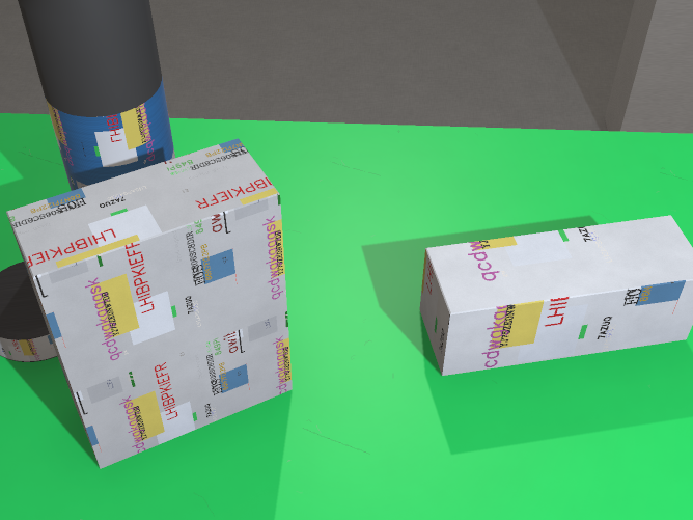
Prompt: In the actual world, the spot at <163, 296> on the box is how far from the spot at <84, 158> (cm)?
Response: 18.8 cm.

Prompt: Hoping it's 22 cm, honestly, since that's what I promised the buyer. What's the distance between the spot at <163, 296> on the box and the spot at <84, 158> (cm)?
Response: 18.8 cm.

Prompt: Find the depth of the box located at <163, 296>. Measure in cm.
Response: 53.5 cm.

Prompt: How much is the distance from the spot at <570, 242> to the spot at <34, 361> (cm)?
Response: 41.3 cm.

